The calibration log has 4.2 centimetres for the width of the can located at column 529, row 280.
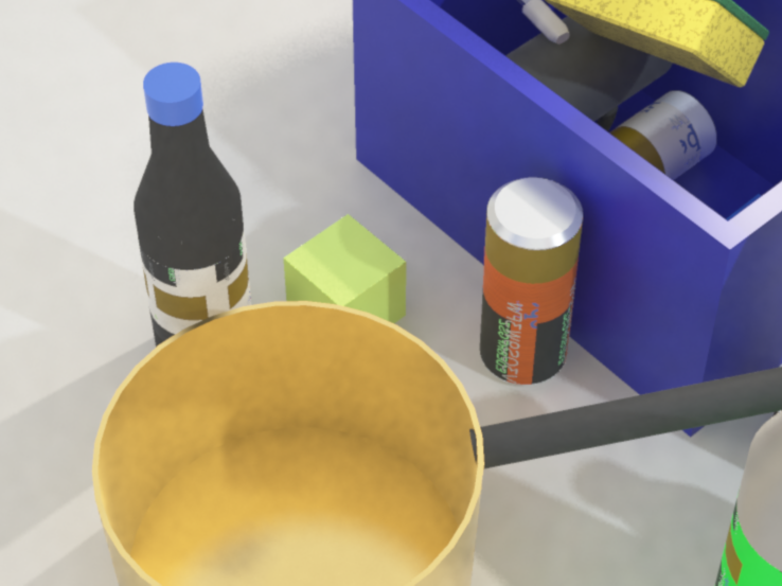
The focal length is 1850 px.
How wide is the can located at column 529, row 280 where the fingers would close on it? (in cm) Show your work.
Actual size = 4.2 cm (from the question)
Answer: 4.2 cm
